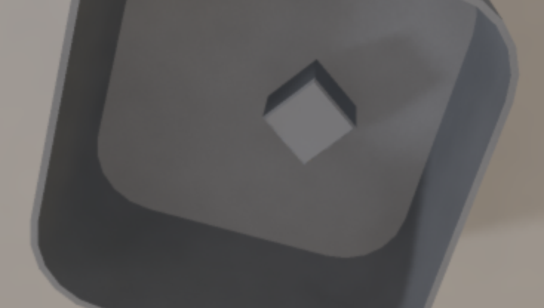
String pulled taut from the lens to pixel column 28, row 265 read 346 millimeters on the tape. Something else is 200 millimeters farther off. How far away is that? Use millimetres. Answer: 546 millimeters
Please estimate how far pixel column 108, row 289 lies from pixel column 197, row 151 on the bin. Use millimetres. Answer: 64 millimeters
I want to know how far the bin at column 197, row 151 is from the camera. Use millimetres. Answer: 316 millimeters
